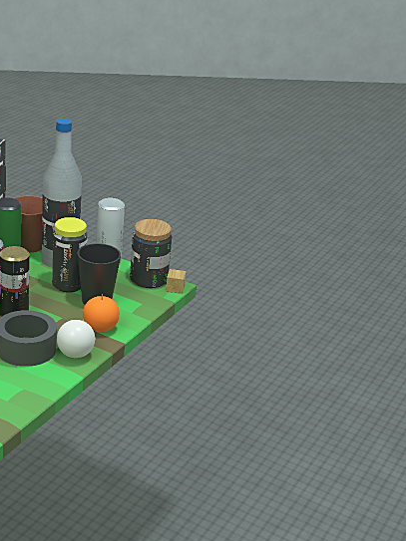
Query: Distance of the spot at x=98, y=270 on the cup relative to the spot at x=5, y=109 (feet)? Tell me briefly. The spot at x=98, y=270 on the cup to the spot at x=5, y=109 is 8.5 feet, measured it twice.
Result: 8.5 feet, going by the figure you gave.
